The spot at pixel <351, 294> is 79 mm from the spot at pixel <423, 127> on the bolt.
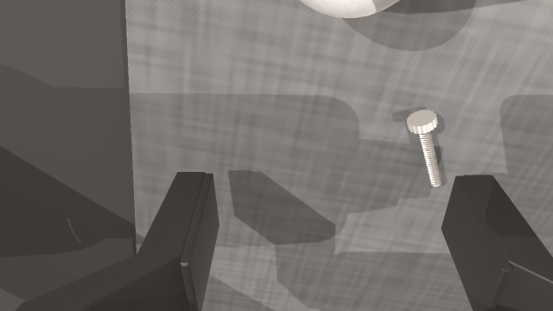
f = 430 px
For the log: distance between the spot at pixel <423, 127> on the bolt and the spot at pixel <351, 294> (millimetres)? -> Based on your figure, 79 mm.
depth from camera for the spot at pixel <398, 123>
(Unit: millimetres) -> That's 113 mm.
